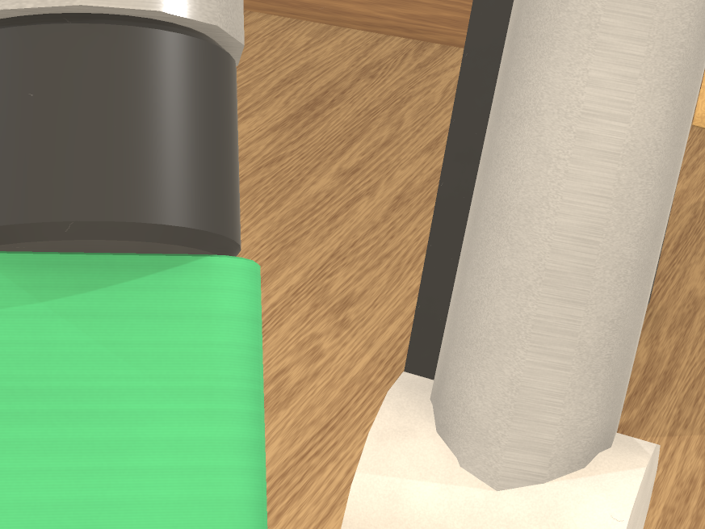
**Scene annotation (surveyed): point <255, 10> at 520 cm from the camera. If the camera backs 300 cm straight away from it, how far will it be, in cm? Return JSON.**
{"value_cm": 820}

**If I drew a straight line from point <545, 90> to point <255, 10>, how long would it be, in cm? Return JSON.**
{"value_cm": 440.2}

